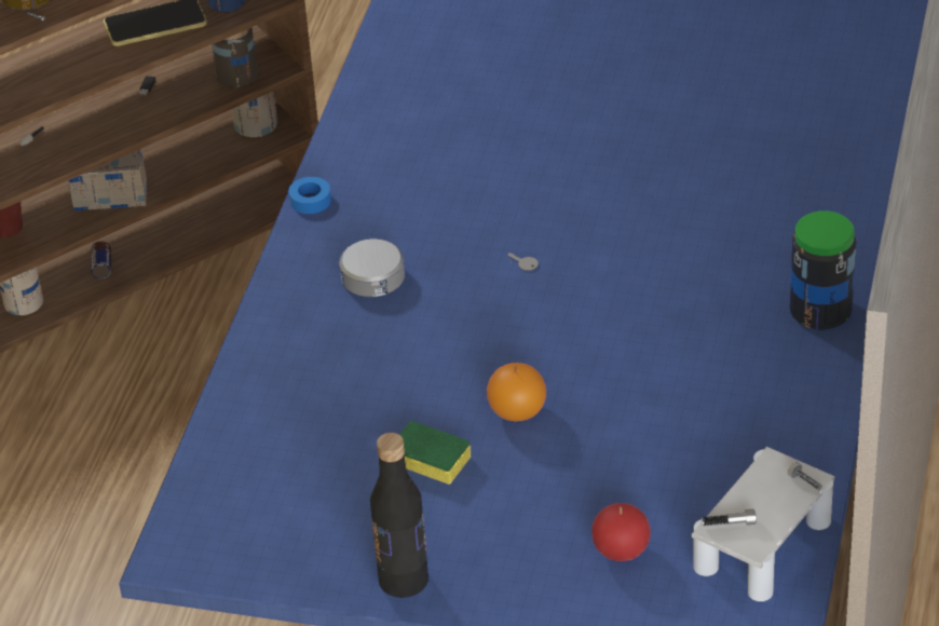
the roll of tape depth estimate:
3.86 m.
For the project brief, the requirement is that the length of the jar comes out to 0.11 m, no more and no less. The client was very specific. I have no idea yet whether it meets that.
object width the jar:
0.08 m.
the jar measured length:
0.15 m.
